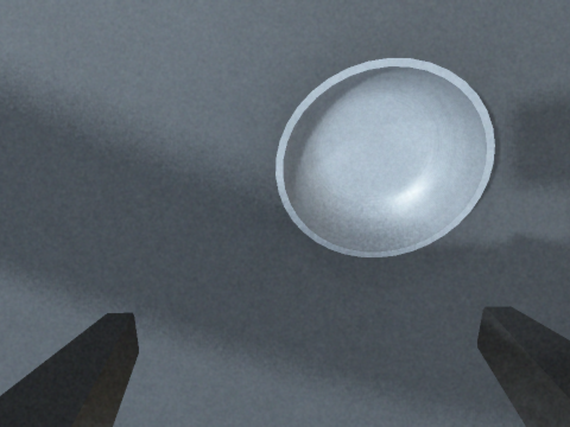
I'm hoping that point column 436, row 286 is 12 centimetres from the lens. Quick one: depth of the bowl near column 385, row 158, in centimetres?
about 20.9 centimetres

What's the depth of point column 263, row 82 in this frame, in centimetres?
about 19.5 centimetres

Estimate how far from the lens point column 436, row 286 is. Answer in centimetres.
about 25 centimetres

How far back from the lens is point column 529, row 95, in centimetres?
about 19.9 centimetres

